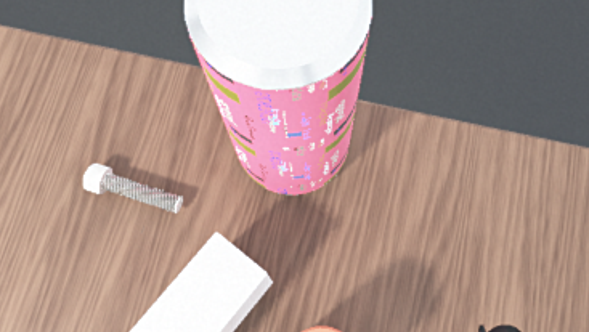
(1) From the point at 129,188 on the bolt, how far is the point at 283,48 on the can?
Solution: Approximately 14.5 cm
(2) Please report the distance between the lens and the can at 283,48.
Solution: Approximately 16.9 cm
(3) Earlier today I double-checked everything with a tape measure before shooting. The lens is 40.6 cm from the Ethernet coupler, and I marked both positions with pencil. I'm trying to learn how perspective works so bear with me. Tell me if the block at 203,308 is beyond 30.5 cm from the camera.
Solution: No
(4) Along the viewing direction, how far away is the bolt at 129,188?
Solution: Approximately 28.9 cm
